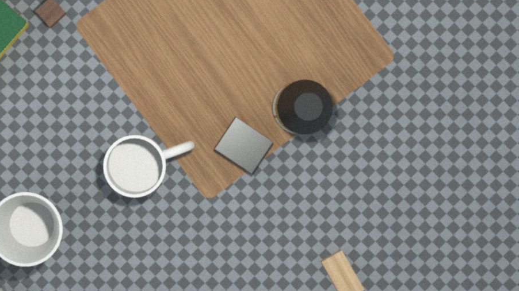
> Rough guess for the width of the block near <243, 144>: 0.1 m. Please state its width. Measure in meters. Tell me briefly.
Width-wise, the block near <243, 144> comes in at 0.05 m.
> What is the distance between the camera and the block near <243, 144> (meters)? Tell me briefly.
The depth of the block near <243, 144> is 1.77 m.
